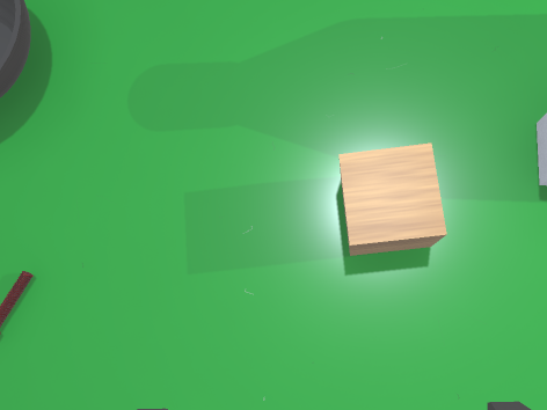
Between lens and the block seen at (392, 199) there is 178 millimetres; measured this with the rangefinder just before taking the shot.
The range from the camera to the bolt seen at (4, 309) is 229 millimetres.
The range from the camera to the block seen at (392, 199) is 178 millimetres.
